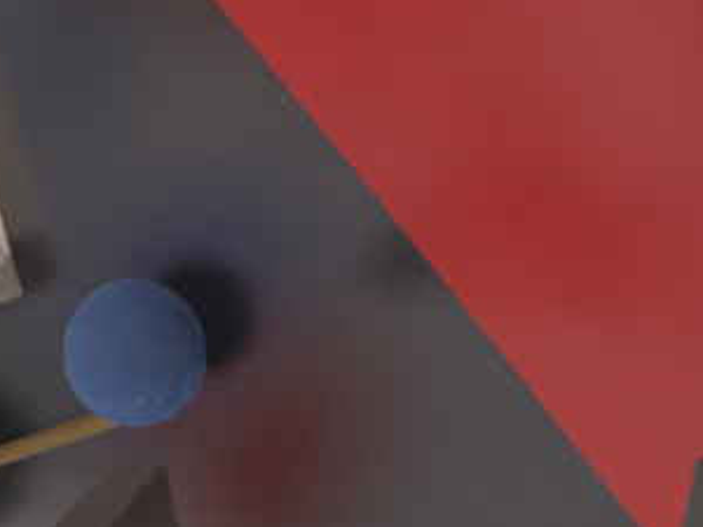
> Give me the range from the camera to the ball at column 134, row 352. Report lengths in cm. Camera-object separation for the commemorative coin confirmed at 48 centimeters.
about 17.4 centimeters
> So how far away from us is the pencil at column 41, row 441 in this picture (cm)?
about 24 centimeters
